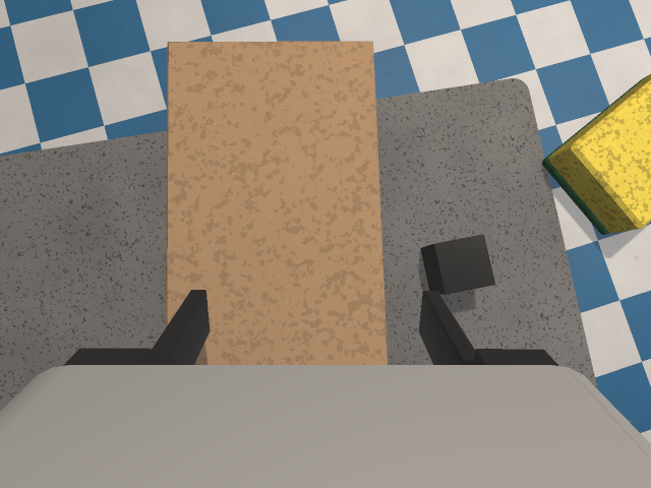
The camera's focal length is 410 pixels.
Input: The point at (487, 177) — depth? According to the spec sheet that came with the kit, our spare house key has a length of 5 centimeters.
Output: approx. 23.7 centimeters
